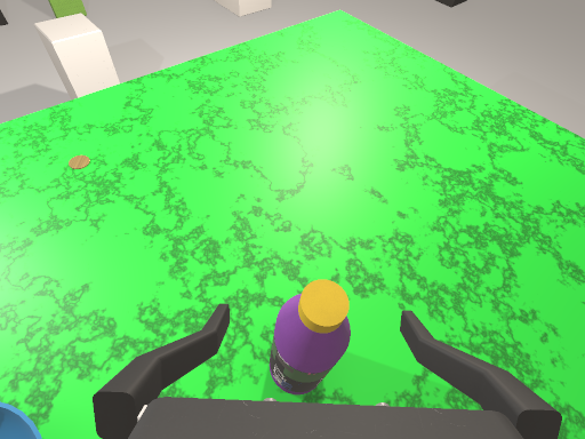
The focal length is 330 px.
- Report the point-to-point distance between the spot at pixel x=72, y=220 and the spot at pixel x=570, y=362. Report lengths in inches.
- Around 23.2 inches, point to point.
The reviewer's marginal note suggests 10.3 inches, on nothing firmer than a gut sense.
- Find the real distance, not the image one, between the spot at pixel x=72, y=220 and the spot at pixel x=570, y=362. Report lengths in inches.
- Around 23.2 inches.
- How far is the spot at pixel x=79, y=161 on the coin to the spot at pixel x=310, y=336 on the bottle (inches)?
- Around 16.5 inches, point to point.
